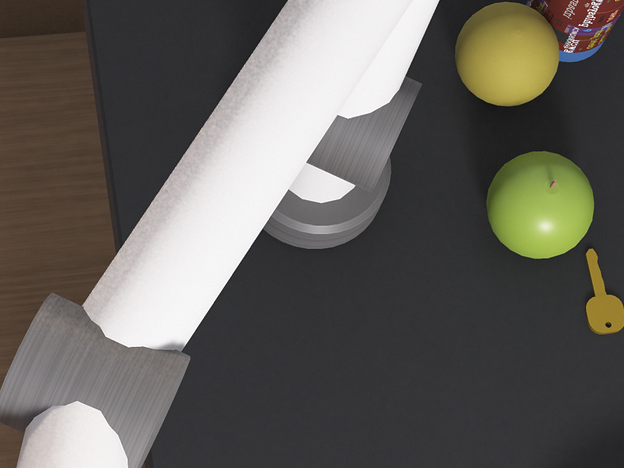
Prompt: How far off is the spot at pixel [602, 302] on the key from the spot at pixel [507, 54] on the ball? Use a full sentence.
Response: The 3D distance between the spot at pixel [507, 54] on the ball and the spot at pixel [602, 302] on the key comes to 0.6 feet.

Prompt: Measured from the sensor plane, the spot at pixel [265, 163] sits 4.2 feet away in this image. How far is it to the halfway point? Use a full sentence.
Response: Going by the figure you gave, it's 2.1 feet.

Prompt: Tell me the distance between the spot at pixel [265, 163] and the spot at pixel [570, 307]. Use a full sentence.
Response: Going straight from the spot at pixel [265, 163] to the spot at pixel [570, 307] covers 1.3 feet.

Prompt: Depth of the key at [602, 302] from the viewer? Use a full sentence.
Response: The camera depth at the key at [602, 302] is 5.3 feet.

